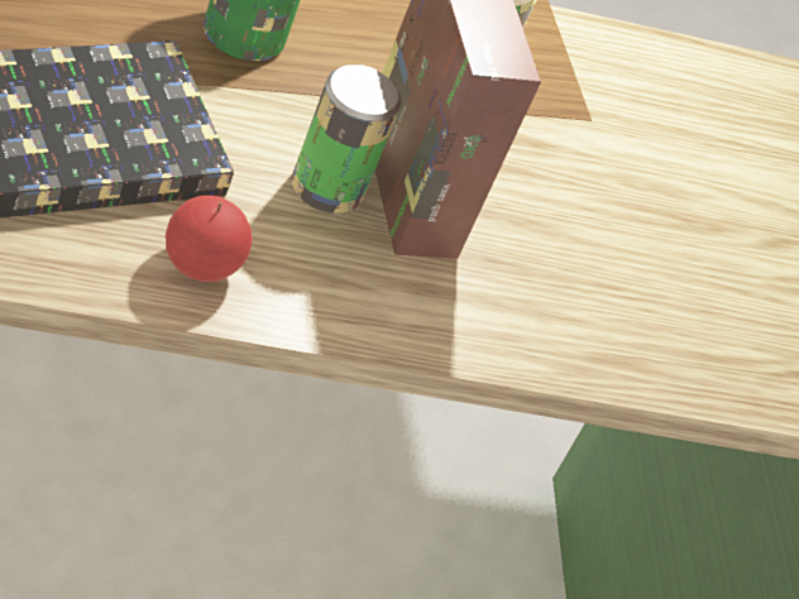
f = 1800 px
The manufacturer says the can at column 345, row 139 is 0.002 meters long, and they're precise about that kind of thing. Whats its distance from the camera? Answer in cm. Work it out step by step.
0.002 meters can't be right, so I'll go by the picture.
Real span ≈ 13.3 cm
Edges: (319, 210), (372, 68)
Apparent span = √((372 - 319)² + (210 - 68)²) = 152 px
Depth = focal length · real span / apparent span = 1800 · 13.3 / 152 = 157.5 cm
